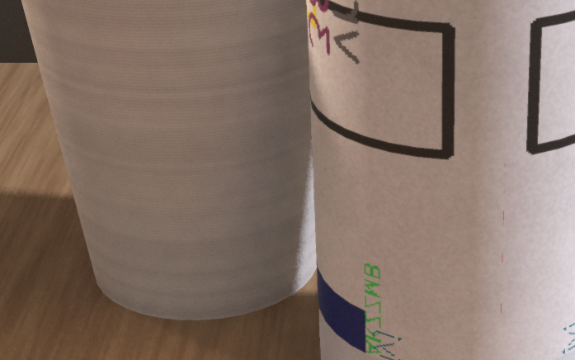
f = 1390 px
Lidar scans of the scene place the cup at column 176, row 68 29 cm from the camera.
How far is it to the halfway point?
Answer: Going by the figure you gave, it's 14.5 cm.
